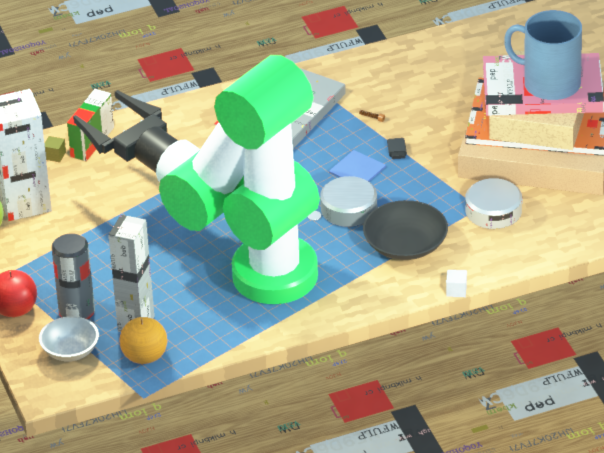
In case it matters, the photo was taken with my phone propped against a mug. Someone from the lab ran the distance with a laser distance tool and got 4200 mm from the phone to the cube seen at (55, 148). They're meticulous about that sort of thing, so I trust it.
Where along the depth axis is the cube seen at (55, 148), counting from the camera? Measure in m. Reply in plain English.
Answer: That's given as 4.2 metres.
